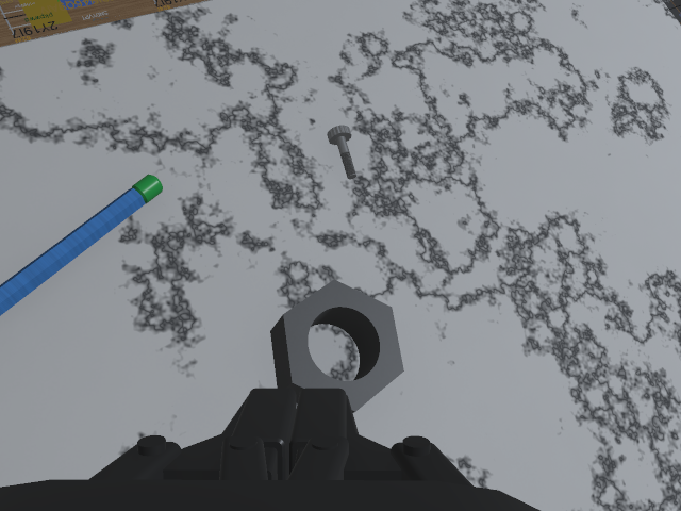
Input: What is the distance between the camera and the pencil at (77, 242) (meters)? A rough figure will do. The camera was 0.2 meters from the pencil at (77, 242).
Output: From what you told me, 0.2 meters.
